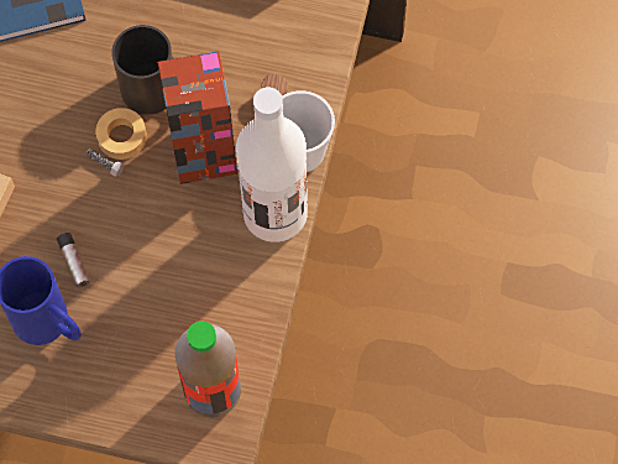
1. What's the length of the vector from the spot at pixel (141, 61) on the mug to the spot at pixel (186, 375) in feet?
roughly 1.5 ft
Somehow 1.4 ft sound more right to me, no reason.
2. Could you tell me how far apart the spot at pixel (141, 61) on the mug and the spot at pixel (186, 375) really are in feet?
roughly 1.5 ft
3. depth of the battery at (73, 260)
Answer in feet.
roughly 6.9 ft
